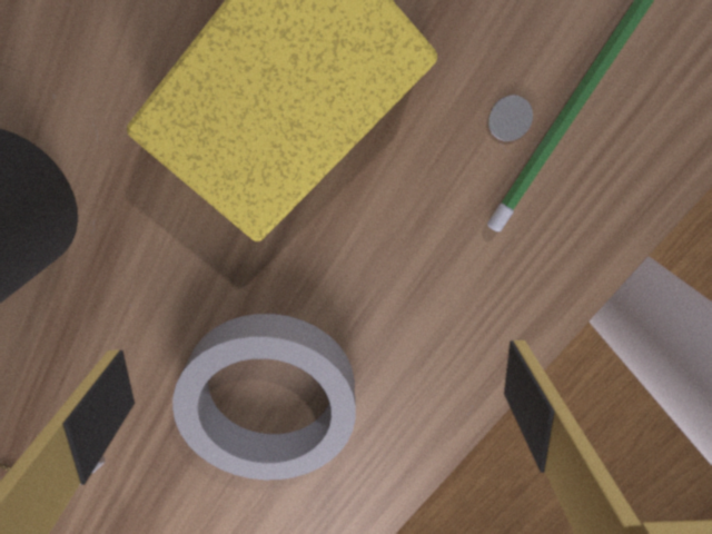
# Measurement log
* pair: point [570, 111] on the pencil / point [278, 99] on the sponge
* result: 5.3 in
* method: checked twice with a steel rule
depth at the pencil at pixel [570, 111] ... 9.2 in
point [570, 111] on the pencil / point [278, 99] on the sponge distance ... 5.3 in
